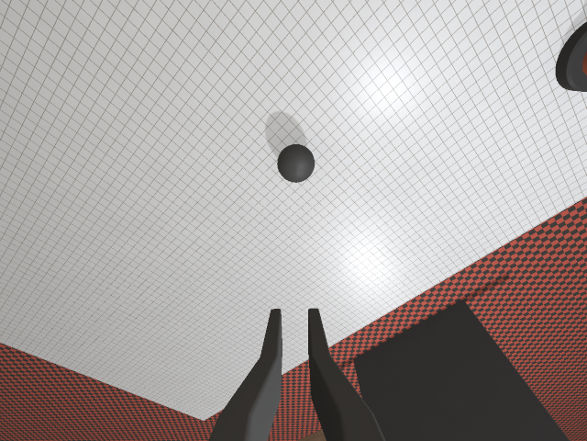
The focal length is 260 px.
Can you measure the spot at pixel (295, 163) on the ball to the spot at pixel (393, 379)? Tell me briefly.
Looks like 66.1 in.
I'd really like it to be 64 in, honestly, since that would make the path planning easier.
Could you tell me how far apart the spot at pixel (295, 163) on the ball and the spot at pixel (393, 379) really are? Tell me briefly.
Somewhere around 66.1 in.
